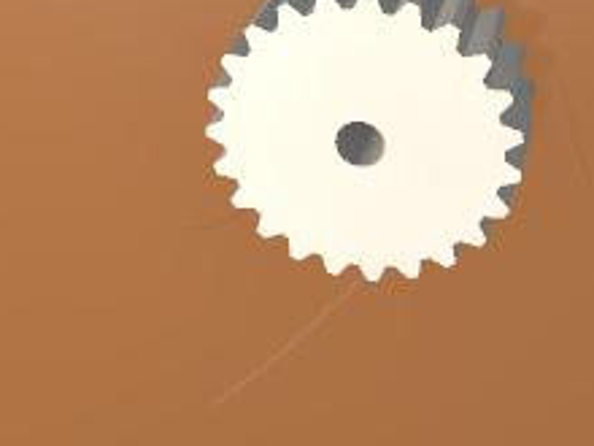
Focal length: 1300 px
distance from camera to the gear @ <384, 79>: 8.3 in
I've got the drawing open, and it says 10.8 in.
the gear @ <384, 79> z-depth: 10.8 in
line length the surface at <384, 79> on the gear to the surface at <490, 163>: 1.1 in
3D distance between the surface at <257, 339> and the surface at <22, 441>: 3.6 in
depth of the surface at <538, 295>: 12.7 in
